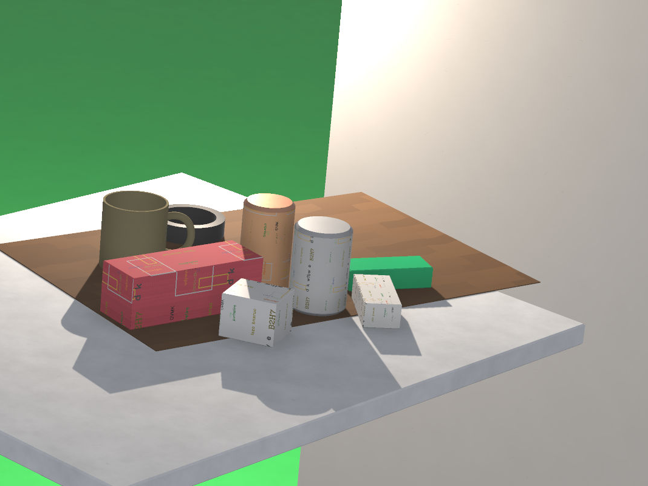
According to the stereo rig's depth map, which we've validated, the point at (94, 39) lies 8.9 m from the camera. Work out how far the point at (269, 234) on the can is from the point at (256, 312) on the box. 0.21 m.
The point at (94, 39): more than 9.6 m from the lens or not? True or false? False.
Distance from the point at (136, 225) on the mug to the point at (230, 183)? 3.36 m.
